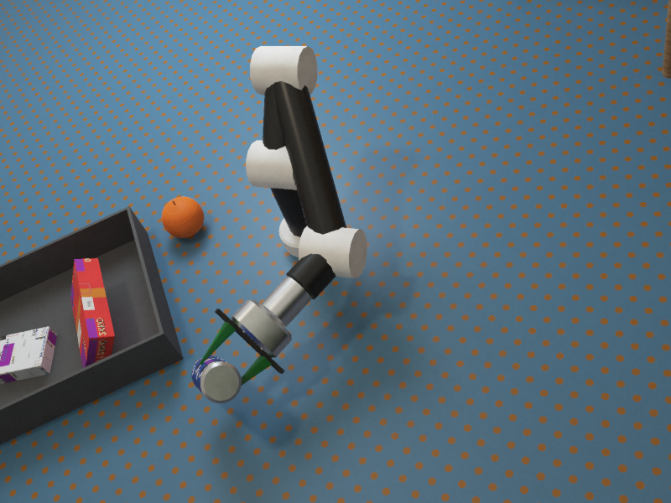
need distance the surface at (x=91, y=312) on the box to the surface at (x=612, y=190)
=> About 0.83 metres.
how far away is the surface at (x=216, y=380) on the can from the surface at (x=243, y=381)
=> 0.077 metres or so.
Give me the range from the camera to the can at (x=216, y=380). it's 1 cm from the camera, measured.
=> It looks closer to 0.996 metres, so I'd double-check that 1 cm.
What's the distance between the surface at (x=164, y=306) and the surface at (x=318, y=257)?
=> It's about 0.319 metres.
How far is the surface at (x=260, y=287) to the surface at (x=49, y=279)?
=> Roughly 0.413 metres in a straight line.
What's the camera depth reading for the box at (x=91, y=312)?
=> I'd say 1.201 metres.
